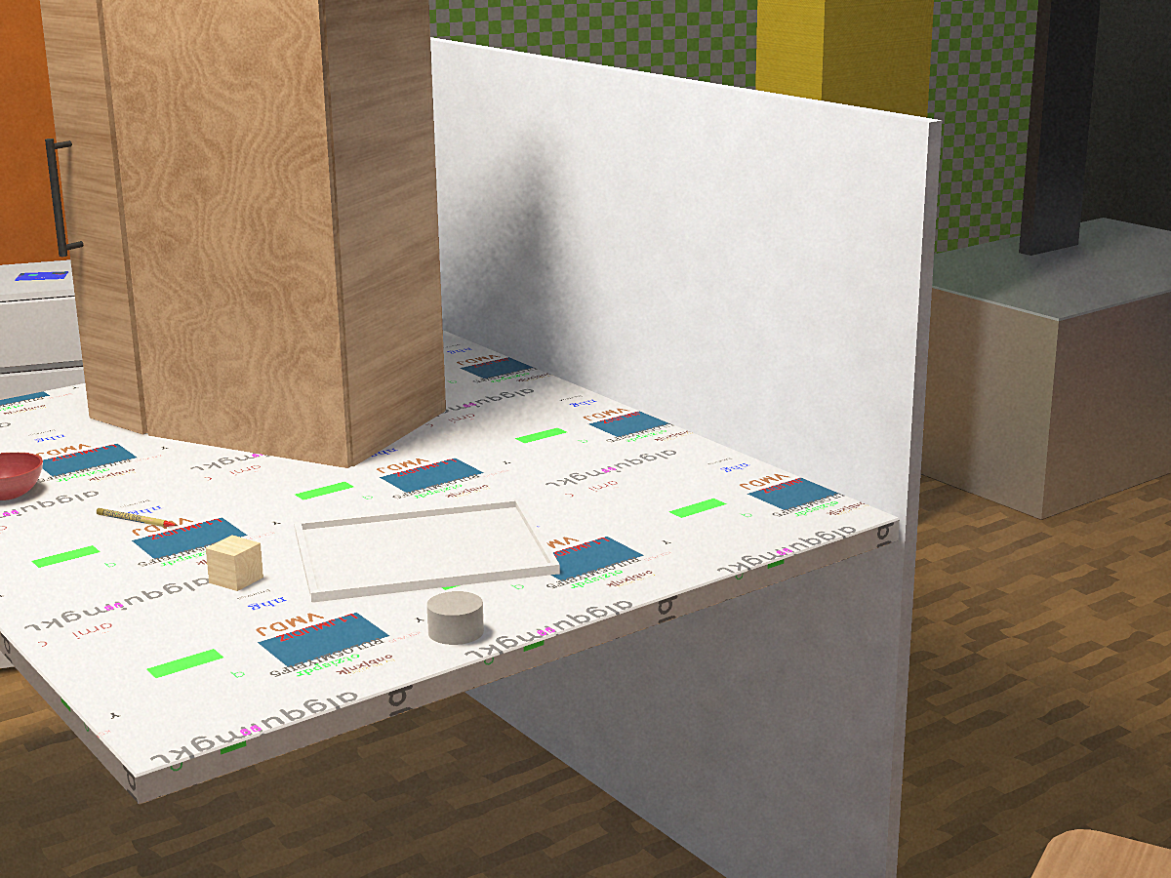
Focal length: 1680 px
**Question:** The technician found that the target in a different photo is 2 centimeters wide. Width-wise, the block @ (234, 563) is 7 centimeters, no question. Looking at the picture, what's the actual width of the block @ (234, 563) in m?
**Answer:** 0.07

